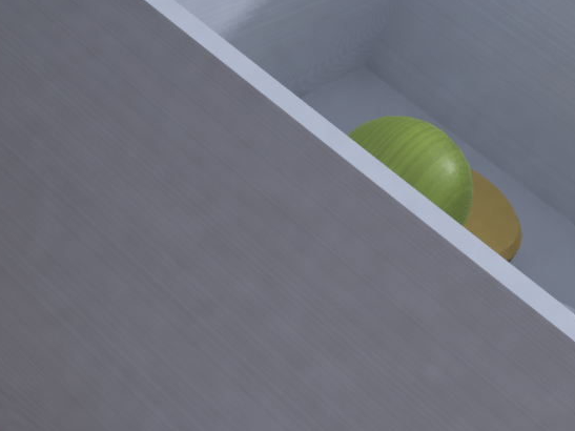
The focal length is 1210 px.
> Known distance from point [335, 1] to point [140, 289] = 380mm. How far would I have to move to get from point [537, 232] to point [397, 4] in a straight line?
194mm
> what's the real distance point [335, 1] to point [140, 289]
380mm
